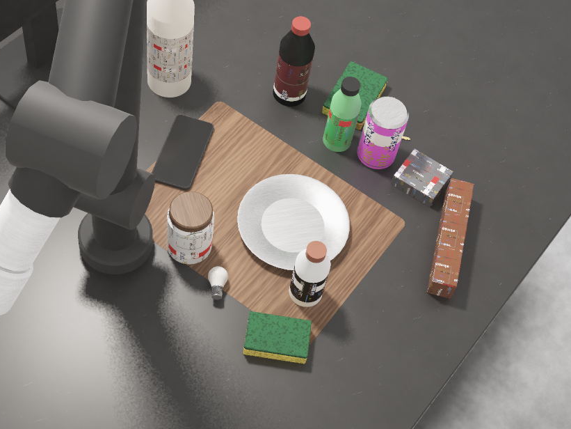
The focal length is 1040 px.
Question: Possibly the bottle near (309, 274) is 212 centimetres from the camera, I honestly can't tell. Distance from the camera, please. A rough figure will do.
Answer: 153 centimetres

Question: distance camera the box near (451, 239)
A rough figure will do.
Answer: 166 centimetres

